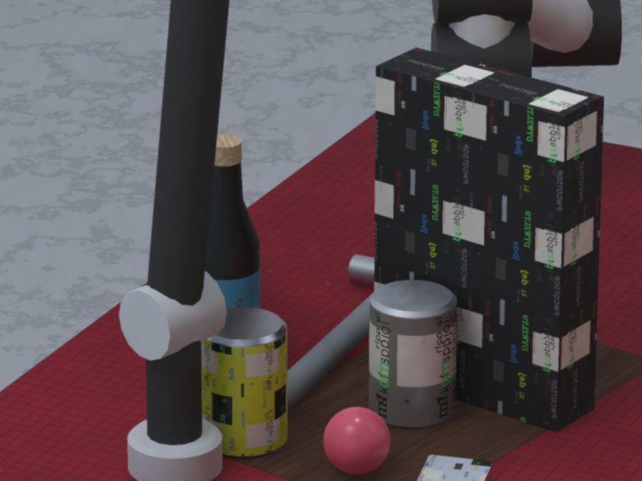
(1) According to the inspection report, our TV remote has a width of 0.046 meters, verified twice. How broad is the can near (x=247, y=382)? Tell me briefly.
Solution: Roughly 0.07 meters.
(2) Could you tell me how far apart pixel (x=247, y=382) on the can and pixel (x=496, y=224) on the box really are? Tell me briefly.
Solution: Straight line: 0.25 meters.
